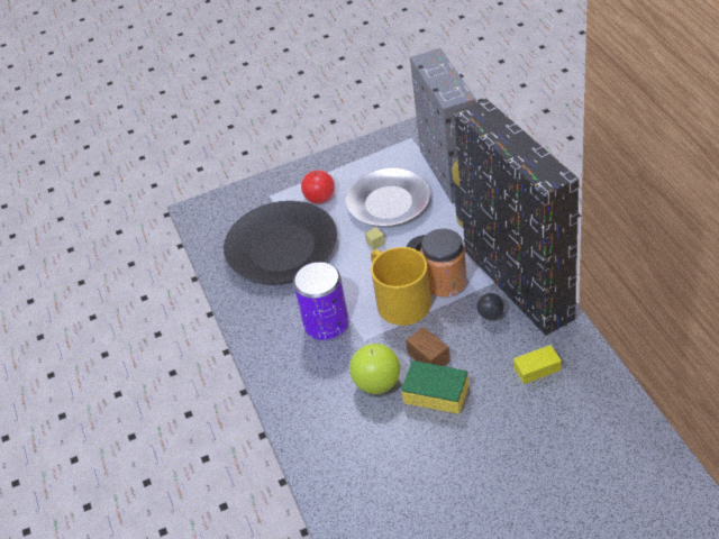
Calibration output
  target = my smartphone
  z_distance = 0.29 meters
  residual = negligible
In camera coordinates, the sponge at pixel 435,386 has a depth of 1.66 meters.
